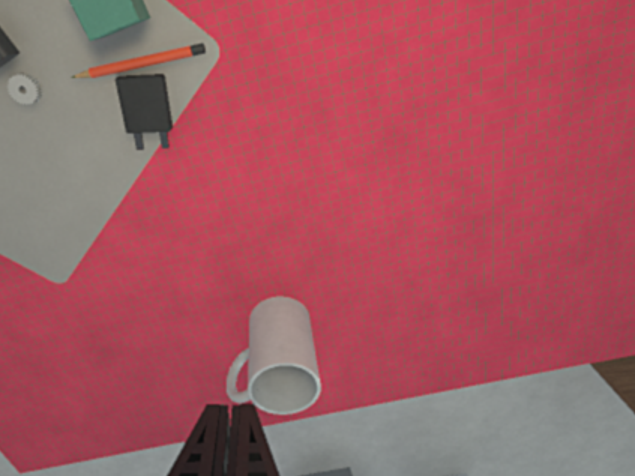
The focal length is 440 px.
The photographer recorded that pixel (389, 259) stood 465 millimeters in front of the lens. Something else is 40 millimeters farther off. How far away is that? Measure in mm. 505 millimeters.
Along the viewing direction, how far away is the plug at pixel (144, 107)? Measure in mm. 346 millimeters.
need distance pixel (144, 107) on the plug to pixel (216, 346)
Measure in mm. 277 millimeters.
